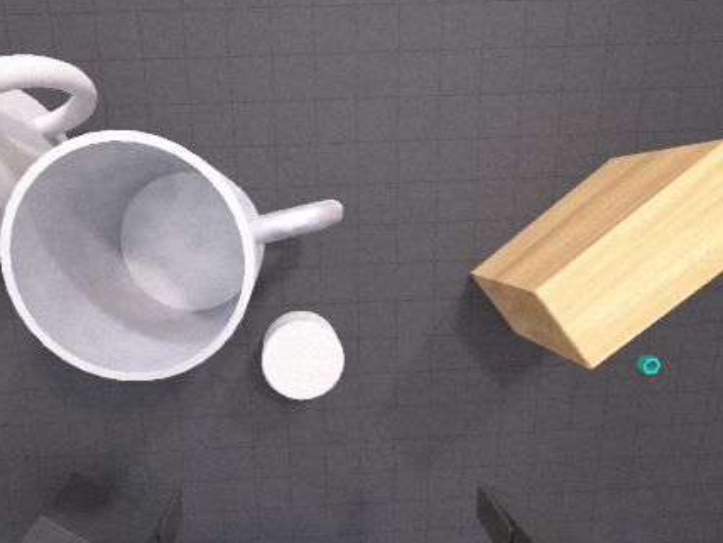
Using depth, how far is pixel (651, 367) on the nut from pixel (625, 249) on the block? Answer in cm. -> 12.4
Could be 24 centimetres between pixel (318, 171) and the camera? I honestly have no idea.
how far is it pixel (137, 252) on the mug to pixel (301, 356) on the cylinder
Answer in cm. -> 10.5
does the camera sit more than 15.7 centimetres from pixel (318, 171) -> Yep
